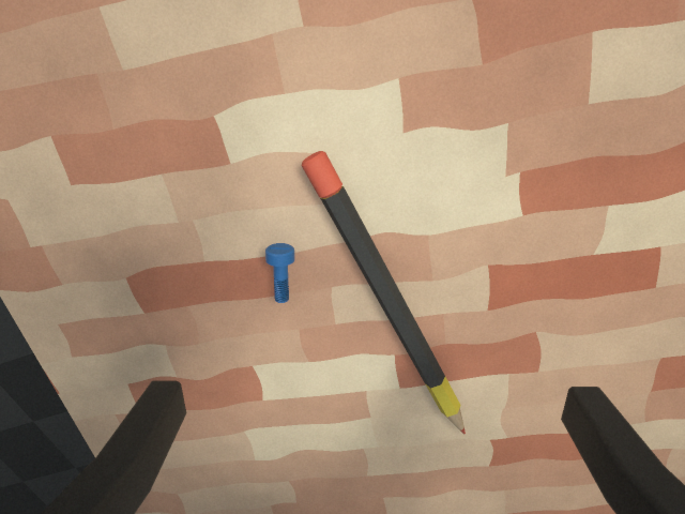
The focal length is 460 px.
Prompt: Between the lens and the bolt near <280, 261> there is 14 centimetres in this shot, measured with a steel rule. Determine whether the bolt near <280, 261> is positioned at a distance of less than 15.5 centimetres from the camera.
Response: yes

